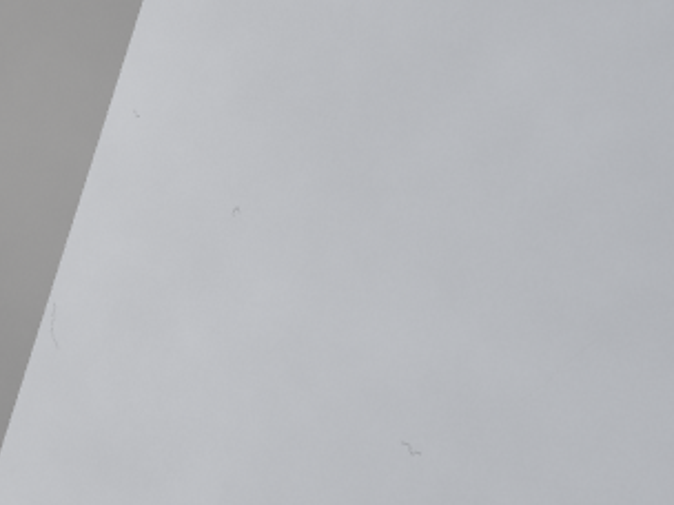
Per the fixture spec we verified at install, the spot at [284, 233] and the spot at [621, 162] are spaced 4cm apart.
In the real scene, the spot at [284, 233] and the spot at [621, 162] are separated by 4cm, point to point.
